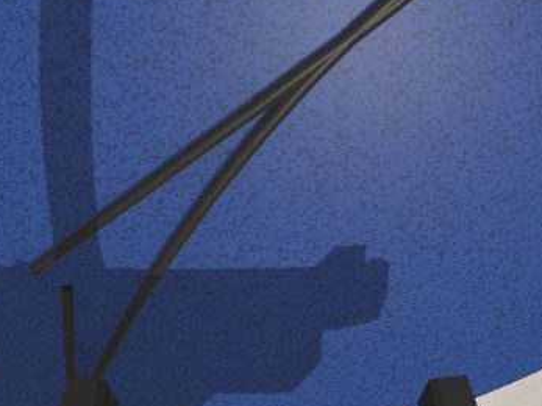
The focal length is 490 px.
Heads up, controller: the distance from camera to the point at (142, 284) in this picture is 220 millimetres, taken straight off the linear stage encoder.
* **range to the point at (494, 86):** 188 millimetres.
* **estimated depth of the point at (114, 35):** 176 millimetres.
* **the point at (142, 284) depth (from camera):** 220 millimetres.
